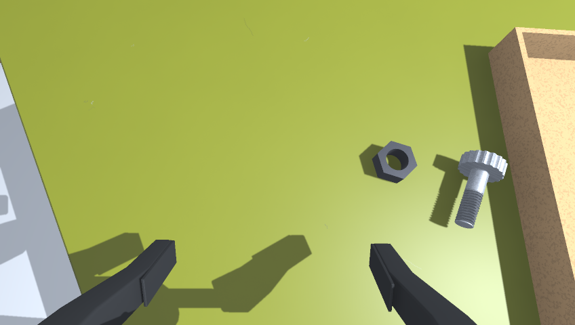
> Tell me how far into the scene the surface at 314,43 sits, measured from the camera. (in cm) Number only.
26.3
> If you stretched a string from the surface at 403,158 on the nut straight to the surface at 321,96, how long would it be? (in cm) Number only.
8
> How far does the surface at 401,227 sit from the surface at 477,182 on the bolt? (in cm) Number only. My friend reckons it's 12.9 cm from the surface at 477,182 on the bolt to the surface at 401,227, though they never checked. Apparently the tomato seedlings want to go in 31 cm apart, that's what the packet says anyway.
6
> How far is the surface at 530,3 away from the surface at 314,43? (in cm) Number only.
21.4
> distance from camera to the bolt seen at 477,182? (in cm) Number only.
20.9
